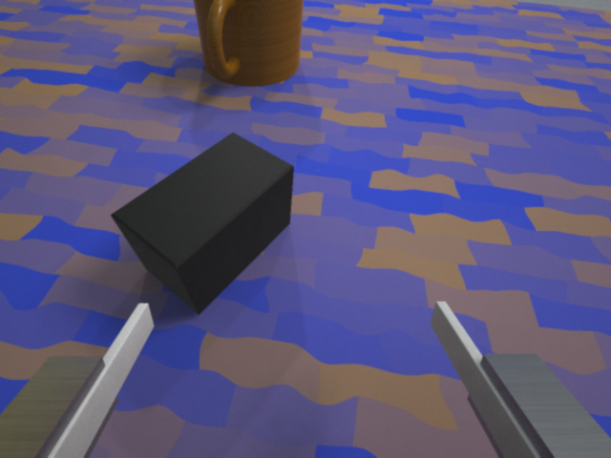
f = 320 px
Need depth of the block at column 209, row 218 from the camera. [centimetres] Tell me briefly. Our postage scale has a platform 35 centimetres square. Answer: Roughly 12.5 centimetres from the viewpoint.
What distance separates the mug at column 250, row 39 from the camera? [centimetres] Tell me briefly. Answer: 24 centimetres.
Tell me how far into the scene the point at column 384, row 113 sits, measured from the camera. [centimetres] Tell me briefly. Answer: Around 26 centimetres.
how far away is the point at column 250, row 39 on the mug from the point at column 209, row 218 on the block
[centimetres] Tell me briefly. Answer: About 18.2 centimetres, straight-line.
